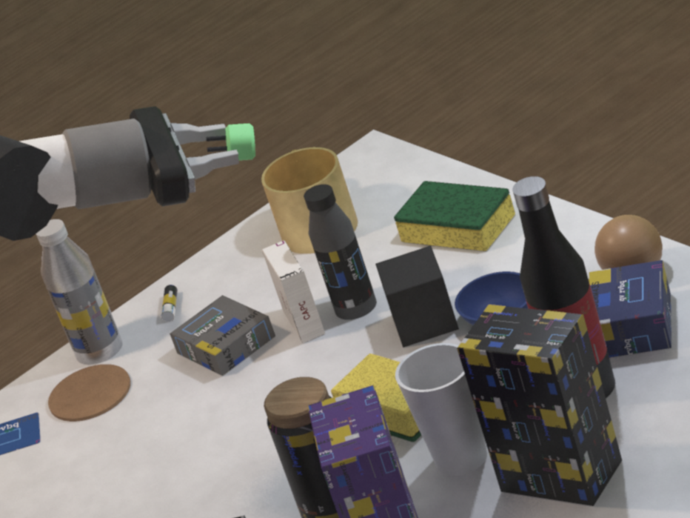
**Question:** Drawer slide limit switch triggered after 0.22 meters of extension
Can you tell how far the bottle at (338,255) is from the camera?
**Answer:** Around 2.42 meters

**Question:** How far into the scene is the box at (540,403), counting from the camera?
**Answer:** Around 2.08 meters

